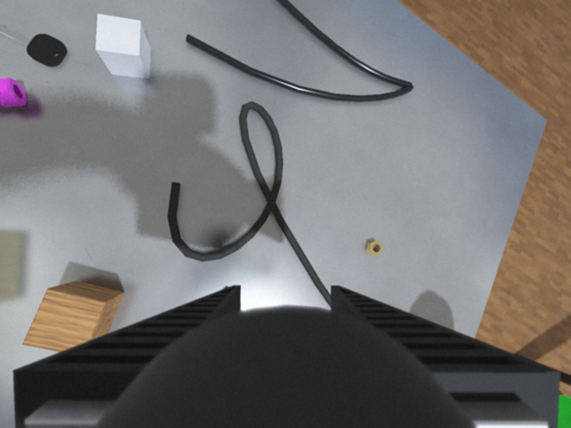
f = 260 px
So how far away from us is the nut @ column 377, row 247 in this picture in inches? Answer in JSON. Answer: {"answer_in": 9.9}
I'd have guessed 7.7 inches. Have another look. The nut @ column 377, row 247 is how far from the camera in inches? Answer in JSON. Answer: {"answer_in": 9.9}
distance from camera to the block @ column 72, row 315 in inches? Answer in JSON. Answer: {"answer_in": 6.4}
